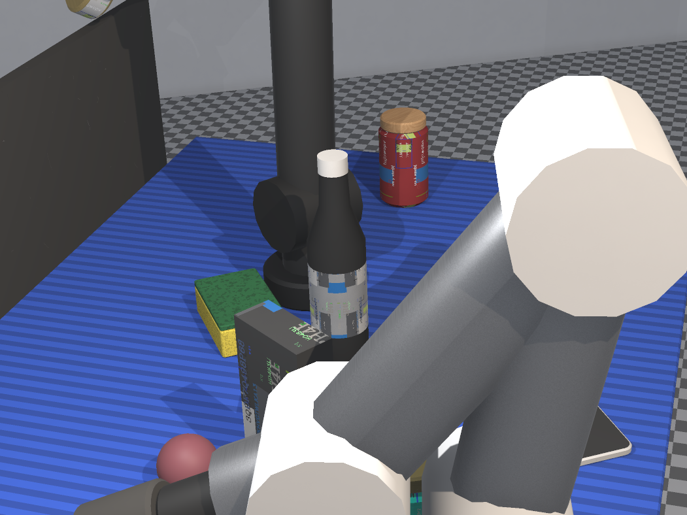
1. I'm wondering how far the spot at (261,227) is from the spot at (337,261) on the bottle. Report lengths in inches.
roughly 7.8 inches
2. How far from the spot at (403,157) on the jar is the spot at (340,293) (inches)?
roughly 15.4 inches
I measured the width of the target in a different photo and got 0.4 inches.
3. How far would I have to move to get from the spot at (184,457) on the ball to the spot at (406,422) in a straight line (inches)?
roughly 15.3 inches
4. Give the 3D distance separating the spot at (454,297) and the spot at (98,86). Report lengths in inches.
roughly 42.7 inches
